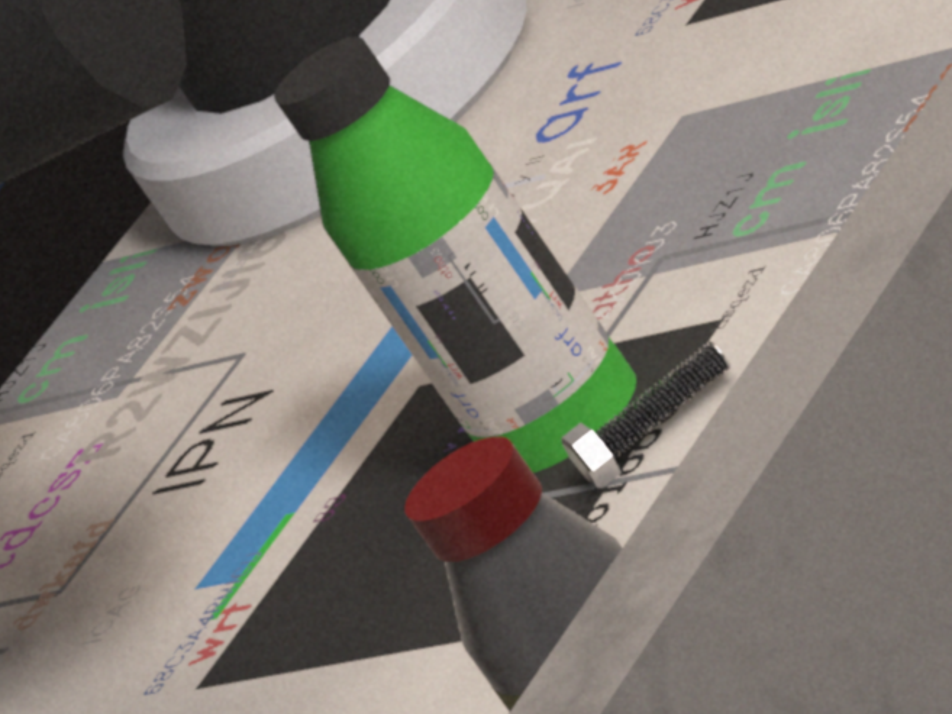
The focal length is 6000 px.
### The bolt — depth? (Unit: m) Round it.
1.7 m

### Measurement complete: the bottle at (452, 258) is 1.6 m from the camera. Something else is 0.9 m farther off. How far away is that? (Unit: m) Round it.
2.5 m

